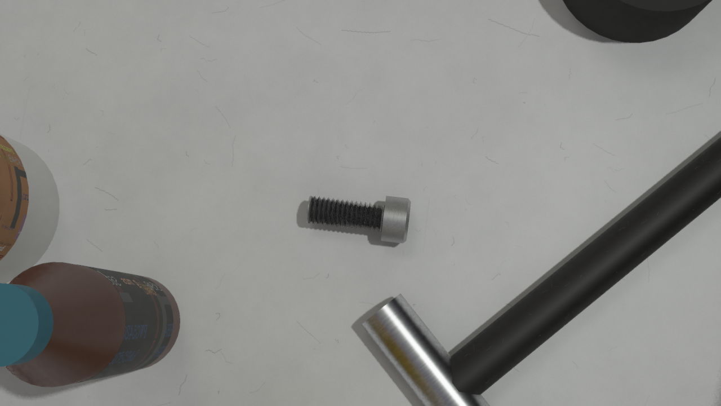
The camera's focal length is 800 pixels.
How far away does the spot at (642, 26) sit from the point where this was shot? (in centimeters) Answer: 43.5
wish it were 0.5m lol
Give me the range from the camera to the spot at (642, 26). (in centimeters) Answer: 43.5
